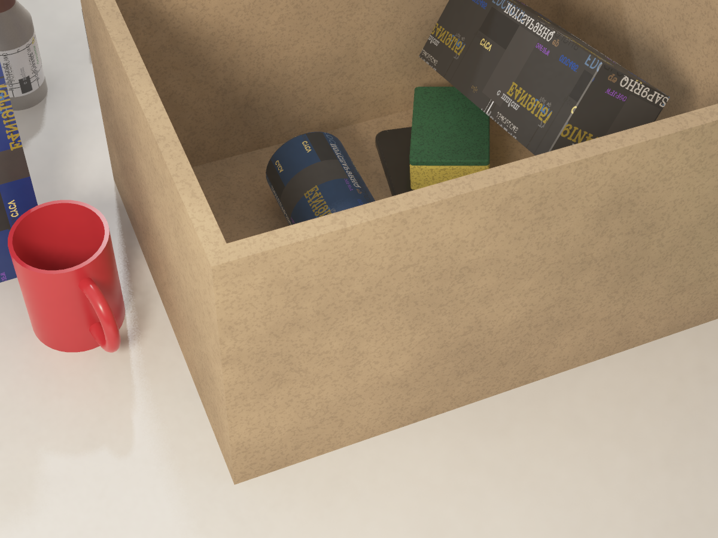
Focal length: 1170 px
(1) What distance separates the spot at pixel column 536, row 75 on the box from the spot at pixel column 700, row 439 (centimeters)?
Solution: 27.2
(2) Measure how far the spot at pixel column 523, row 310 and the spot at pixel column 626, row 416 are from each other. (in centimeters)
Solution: 12.4
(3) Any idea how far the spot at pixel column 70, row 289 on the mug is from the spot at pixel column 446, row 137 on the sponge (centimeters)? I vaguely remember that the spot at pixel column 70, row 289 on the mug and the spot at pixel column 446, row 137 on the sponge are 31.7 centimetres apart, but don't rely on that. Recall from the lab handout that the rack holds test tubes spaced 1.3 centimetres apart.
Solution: 31.6
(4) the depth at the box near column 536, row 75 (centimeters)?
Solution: 79.9
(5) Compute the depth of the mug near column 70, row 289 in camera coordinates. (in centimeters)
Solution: 78
